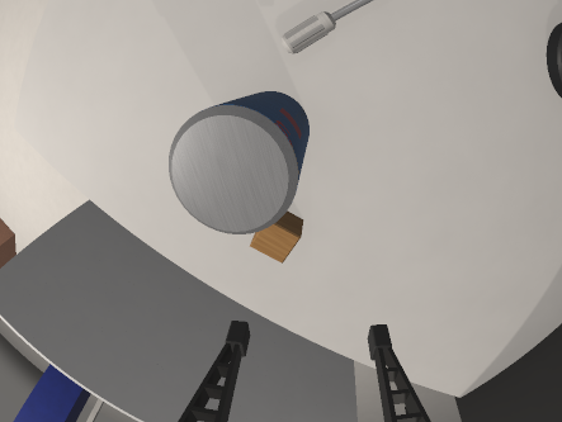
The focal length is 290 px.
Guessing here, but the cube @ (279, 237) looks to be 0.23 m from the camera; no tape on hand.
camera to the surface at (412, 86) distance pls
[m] about 0.207 meters
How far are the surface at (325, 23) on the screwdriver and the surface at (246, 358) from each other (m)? about 0.673 meters
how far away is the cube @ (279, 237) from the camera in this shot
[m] about 0.248 meters
